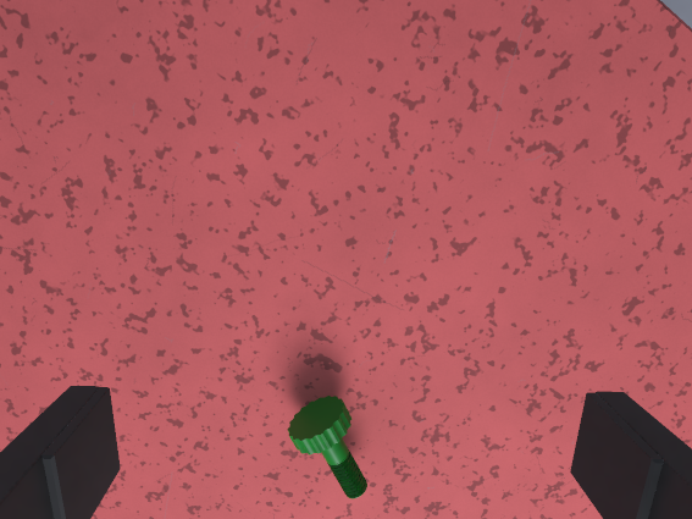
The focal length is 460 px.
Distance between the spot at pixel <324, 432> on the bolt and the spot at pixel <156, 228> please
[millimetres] about 114mm
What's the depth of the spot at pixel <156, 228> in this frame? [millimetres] about 197mm
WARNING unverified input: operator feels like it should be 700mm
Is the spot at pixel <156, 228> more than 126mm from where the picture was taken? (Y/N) Y
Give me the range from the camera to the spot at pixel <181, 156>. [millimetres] about 189mm
